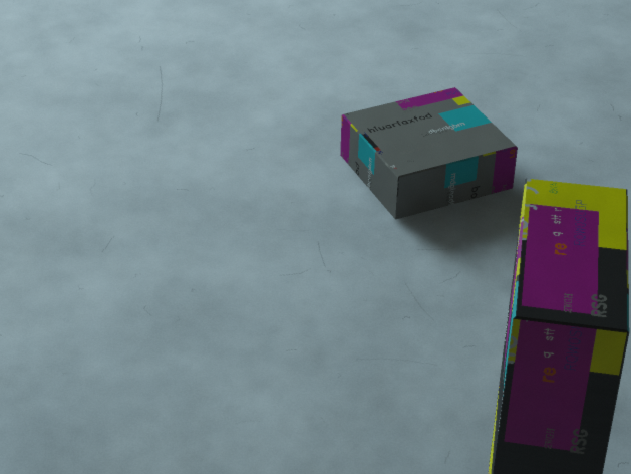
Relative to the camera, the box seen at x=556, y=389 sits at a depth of 0.55 metres.
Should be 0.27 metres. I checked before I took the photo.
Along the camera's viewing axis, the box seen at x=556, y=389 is 0.27 metres out.
